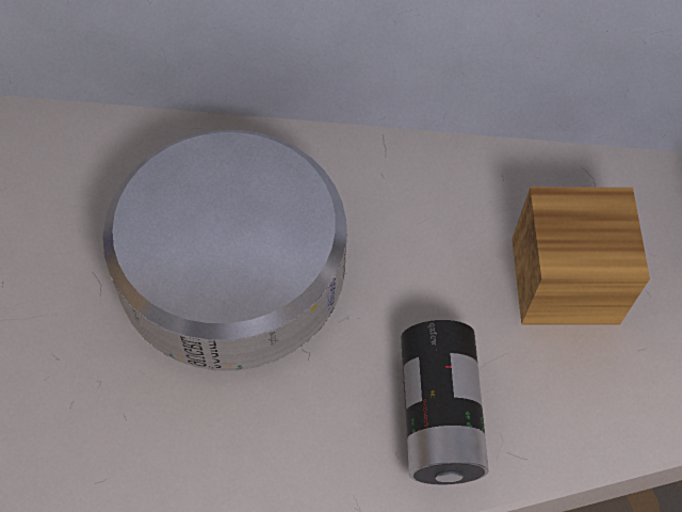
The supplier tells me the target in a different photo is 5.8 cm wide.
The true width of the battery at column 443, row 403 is 2.5 cm.
